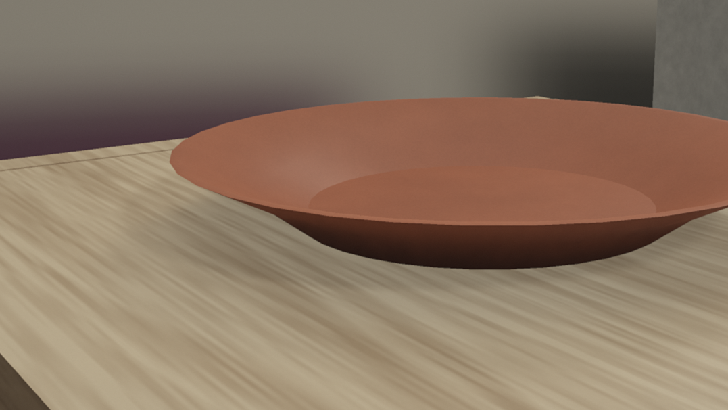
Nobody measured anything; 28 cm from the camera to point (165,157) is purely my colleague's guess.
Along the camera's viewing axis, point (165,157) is 43 cm out.
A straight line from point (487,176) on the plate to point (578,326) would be 13 cm long.
